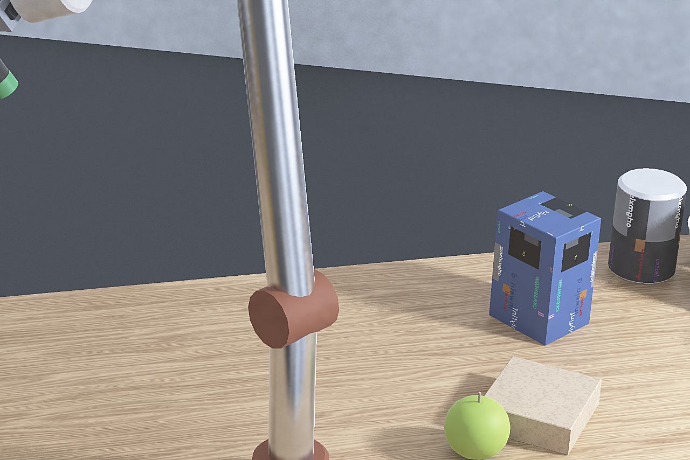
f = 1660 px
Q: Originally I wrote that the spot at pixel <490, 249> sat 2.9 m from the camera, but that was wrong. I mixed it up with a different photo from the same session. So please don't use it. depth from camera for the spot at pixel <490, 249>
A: The spot at pixel <490, 249> has a depth from the camera of 3.65 m.
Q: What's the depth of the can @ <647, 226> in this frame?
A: Measured from the camera, the can @ <647, 226> is 1.78 m away.
